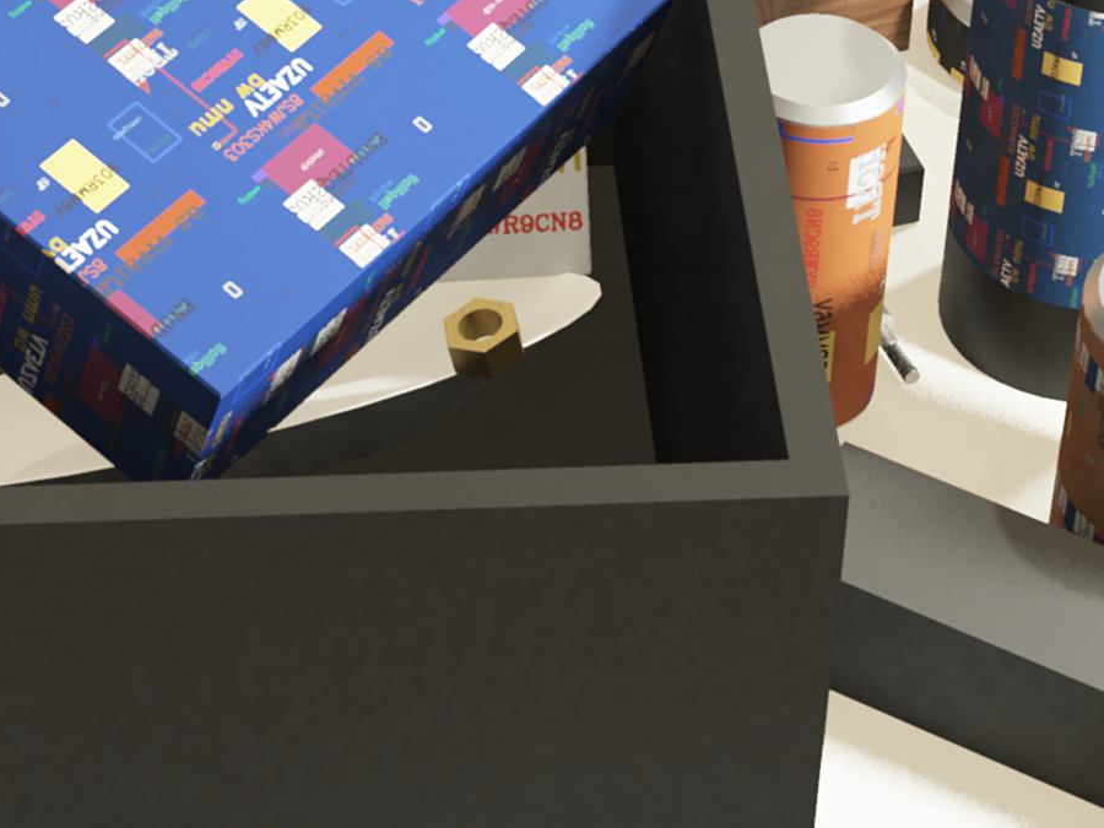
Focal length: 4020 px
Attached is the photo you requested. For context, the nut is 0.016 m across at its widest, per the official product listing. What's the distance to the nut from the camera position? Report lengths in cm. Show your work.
Physical span ≈ 1.6 cm, as given
Edge pixels: (447, 345), (519, 331)
Span in the image = √((519 - 447)² + (345 - 331)²) = 73 px
Depth = focal length × physical span / span in the image = 4020 × 1.6 / 73 = 88.1 cm
